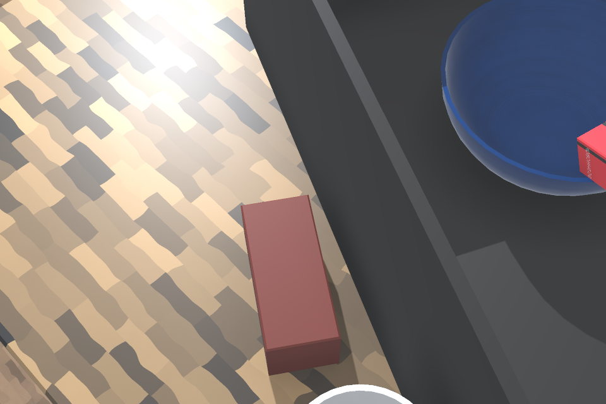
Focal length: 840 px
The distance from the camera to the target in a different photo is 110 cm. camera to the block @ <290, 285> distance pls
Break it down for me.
True span ≈ 4.3 cm
Edges: (254, 290), (327, 278)
Span in pixels = √((327 − 254)² + (290 − 278)²) = 74 px
Distance = focal length × true span / span in pixels = 840 × 4.3 / 74 = 48.8 cm
